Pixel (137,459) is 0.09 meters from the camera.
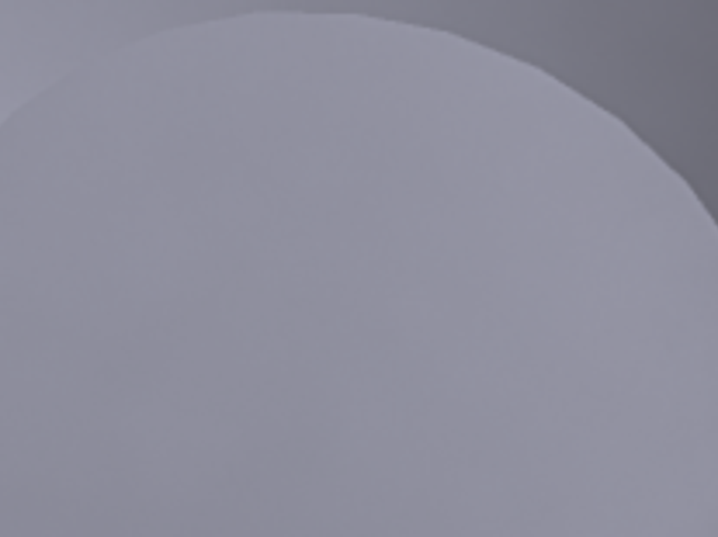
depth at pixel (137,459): 0.09 meters
